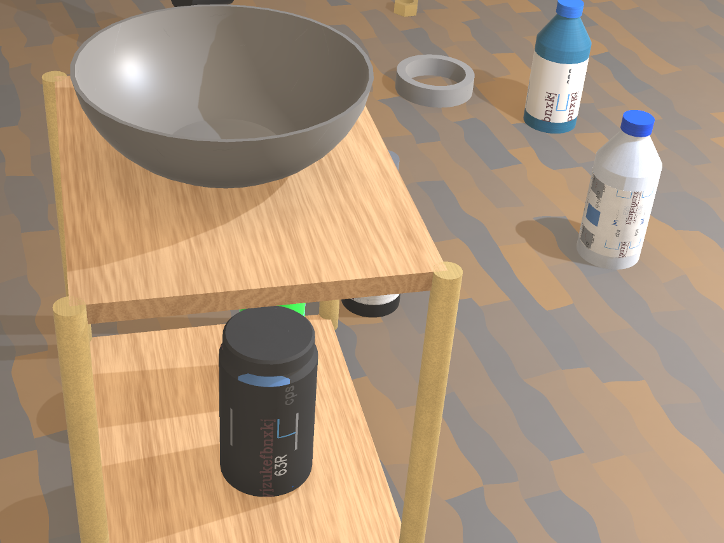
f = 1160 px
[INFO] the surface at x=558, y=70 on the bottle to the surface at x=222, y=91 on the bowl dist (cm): 61.6
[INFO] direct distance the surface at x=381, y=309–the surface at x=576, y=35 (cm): 45.6
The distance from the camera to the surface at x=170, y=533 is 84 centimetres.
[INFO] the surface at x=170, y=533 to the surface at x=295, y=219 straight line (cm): 26.8
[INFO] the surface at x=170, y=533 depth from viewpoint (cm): 84
